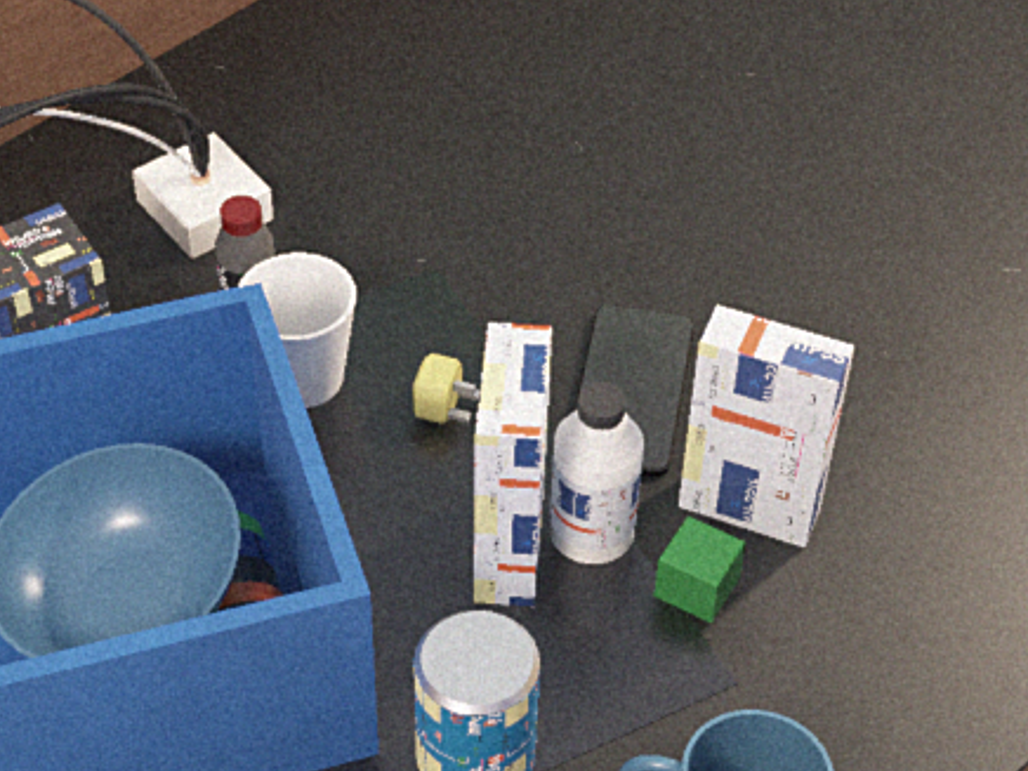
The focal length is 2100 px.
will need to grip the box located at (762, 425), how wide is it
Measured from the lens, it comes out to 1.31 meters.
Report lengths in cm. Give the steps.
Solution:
Distance ≈ 131.0 cm (given)
Edges: (692, 412), (833, 441)
Size in the image = √((833 − 692)² + (441 − 412)²) = 144 px
Real size = distance × size in the image / focal length = 131.0 × 144 / 2100 = 9.0 cm
